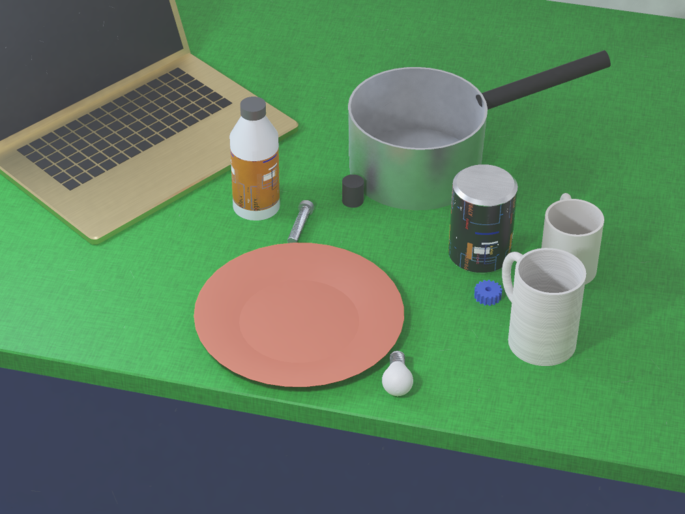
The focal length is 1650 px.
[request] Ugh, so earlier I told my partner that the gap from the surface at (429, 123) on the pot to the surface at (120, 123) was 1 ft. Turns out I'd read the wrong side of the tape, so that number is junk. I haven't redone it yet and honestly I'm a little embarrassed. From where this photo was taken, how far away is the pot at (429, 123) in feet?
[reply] about 7 ft
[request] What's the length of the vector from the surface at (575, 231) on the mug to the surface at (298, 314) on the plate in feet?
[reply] about 1.1 ft
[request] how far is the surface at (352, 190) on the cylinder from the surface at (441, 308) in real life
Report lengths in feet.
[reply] about 0.7 ft
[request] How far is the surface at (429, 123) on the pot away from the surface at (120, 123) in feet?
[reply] about 1.3 ft
